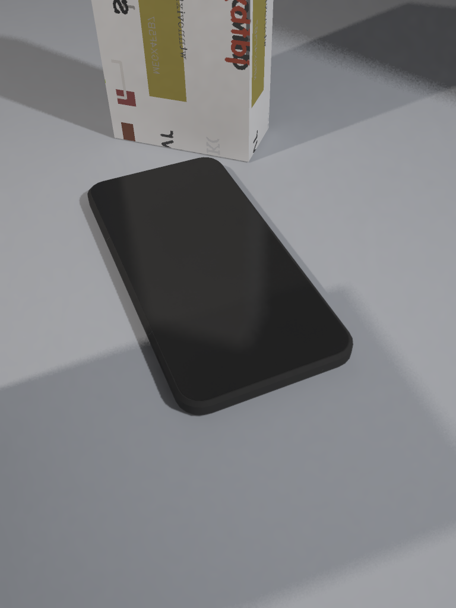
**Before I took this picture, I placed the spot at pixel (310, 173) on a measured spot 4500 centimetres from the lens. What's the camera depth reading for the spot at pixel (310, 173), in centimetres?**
I think there's been a mix-up: it looks like 33.4 centimetres, not 4500 centimetres.

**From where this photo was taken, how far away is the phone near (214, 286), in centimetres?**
Approx. 26 centimetres.

